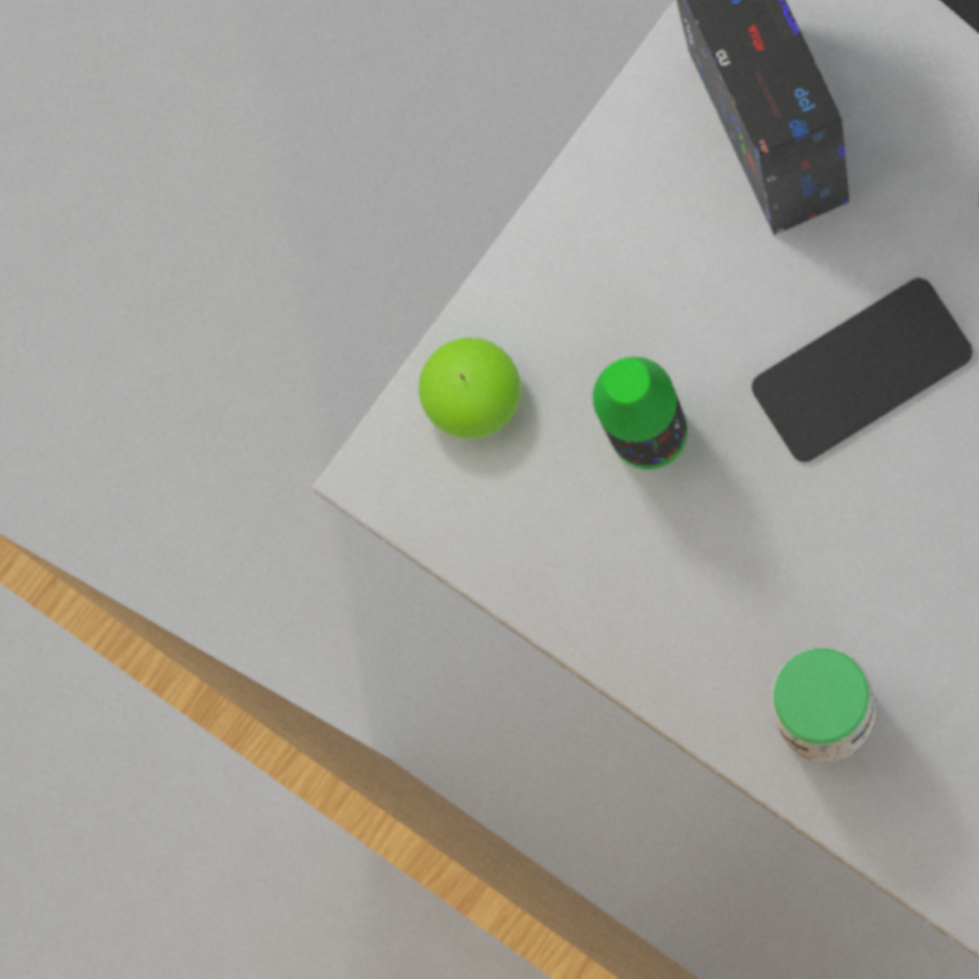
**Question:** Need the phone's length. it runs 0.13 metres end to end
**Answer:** You said it's 0.13 metres.

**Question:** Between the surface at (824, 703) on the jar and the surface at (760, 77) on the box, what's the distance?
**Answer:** It comes to 0.37 metres.

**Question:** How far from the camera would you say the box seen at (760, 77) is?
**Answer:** 1.85 metres.

